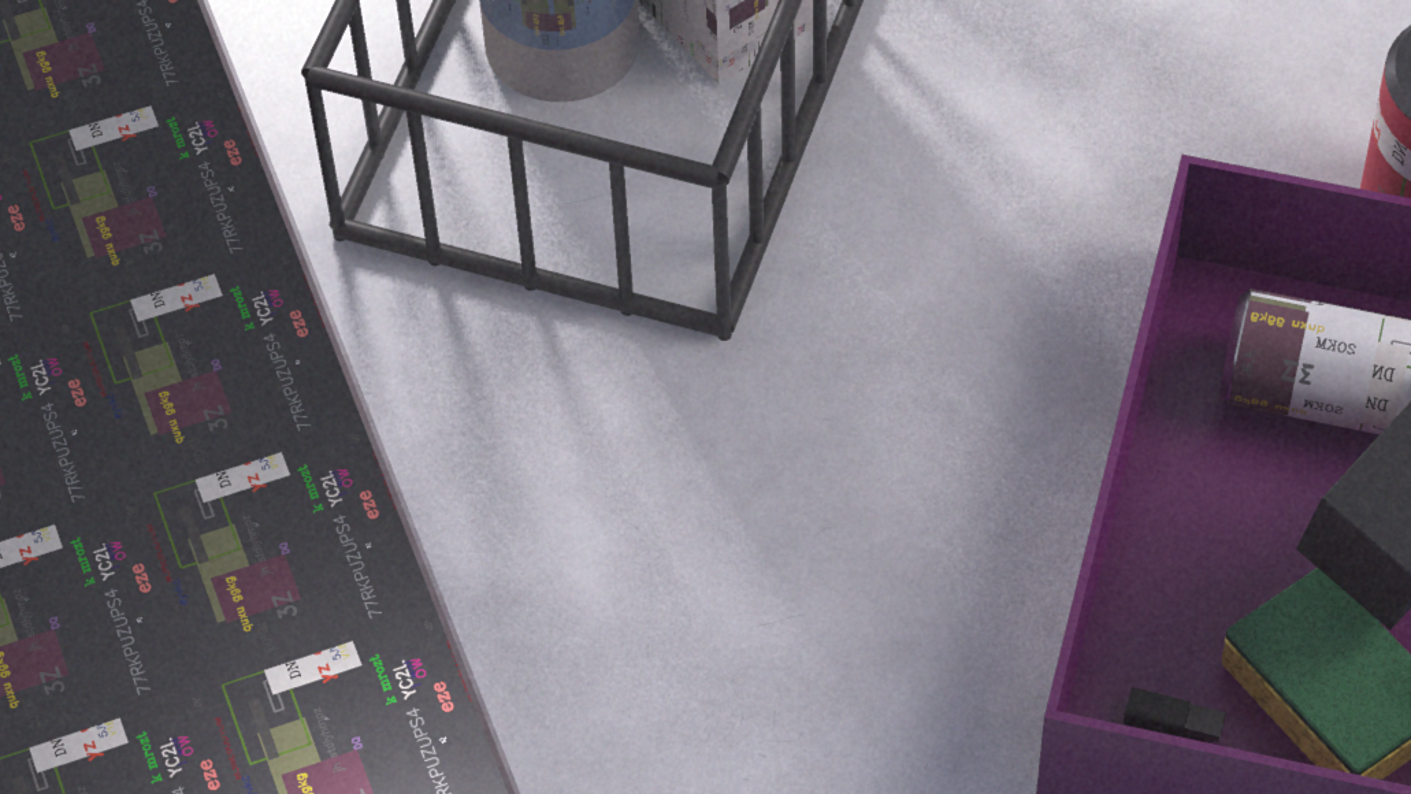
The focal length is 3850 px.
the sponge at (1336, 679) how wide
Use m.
I'd say 0.06 metres.
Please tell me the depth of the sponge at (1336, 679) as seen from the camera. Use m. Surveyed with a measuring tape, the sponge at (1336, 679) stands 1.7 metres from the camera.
No need to estimate: it's 1.7 metres.
